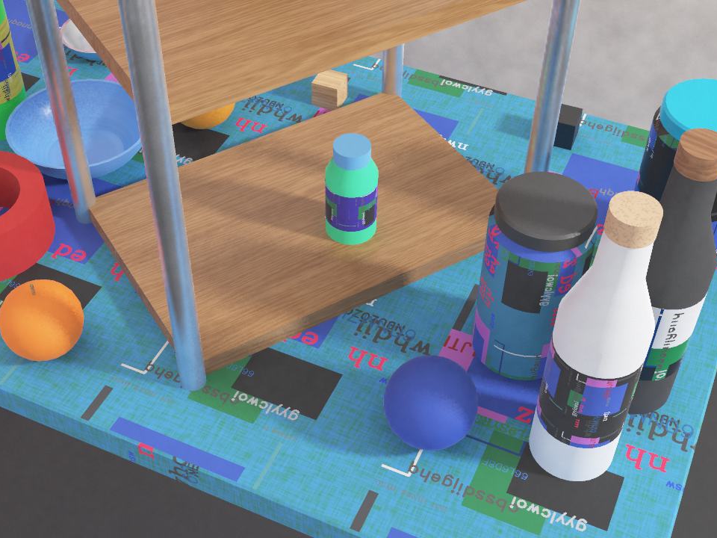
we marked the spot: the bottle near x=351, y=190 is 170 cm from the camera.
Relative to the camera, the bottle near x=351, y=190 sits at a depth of 170 cm.
